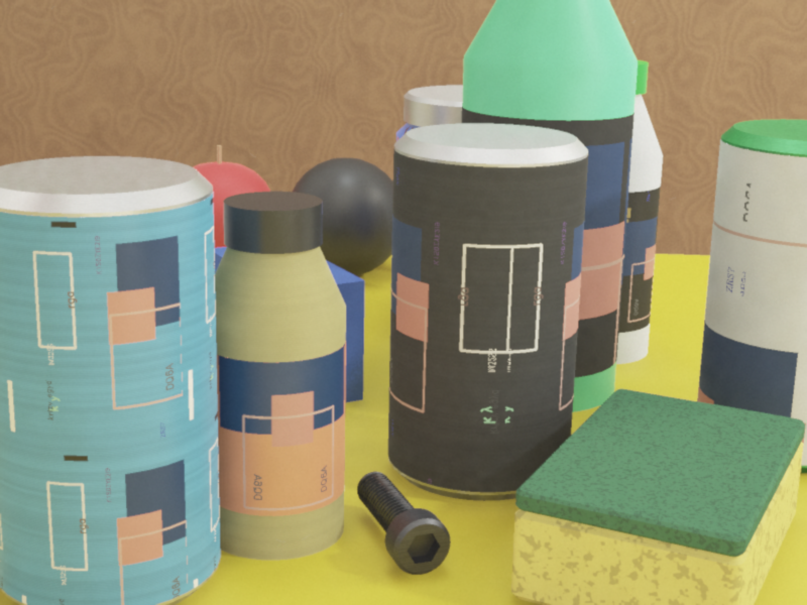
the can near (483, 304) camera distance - 42.1 centimeters
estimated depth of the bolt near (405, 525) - 38.7 centimeters
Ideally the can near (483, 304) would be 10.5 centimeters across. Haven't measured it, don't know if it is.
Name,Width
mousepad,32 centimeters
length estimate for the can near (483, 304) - 13.1 centimeters
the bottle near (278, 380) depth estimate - 38.3 centimeters
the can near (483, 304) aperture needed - 6.4 centimeters
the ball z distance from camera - 69.1 centimeters
